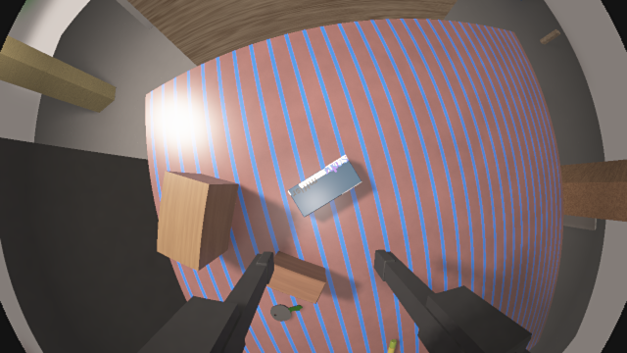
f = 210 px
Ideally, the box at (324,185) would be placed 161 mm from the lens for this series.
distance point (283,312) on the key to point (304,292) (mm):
77
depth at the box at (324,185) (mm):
222
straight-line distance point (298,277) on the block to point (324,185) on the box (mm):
101
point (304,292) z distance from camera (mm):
197
